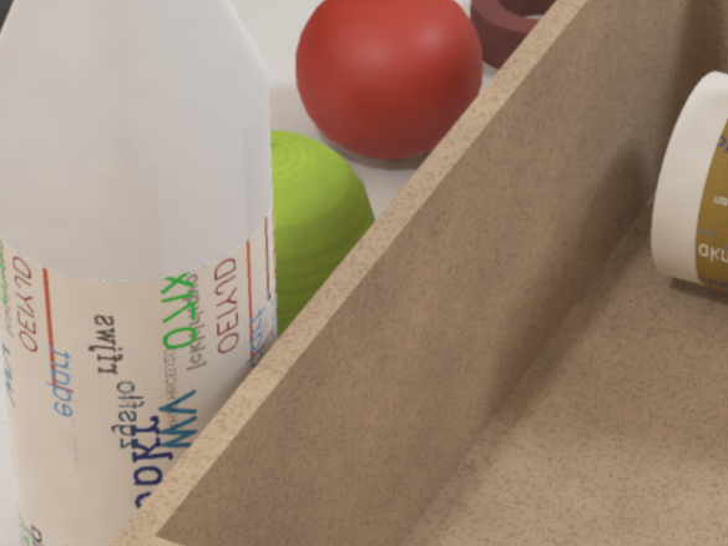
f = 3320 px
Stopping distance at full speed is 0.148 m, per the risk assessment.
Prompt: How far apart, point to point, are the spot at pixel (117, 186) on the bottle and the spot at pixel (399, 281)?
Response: 0.122 m

